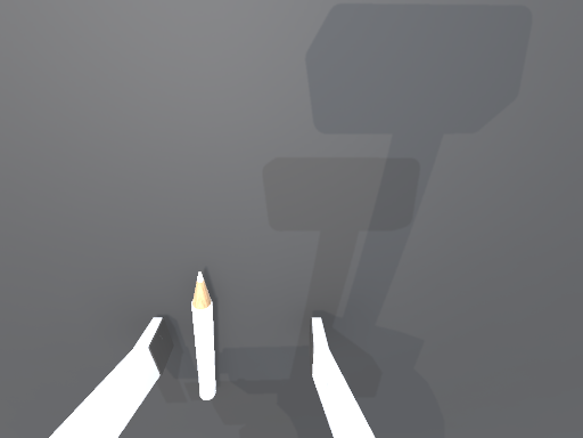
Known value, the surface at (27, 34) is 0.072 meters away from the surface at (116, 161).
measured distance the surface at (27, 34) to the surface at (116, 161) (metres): 0.072
